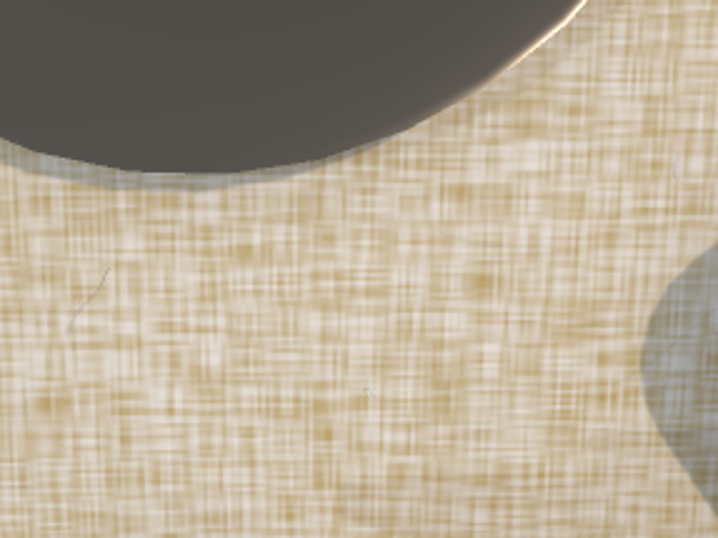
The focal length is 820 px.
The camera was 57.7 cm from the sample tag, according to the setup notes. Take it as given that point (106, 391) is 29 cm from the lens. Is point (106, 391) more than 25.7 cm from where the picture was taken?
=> yes
